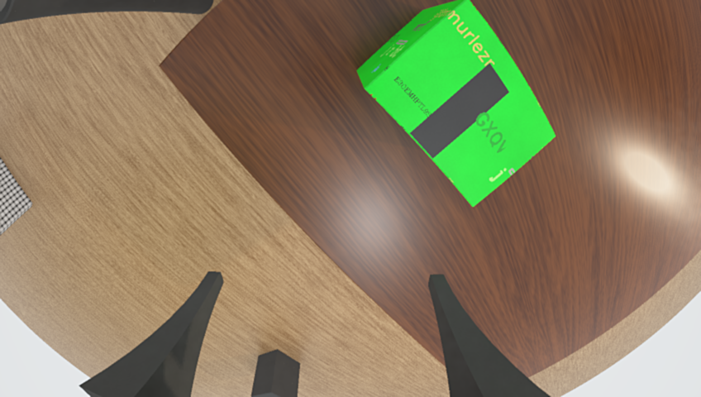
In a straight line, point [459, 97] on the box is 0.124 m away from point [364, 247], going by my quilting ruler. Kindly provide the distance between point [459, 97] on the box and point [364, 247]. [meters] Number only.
0.124

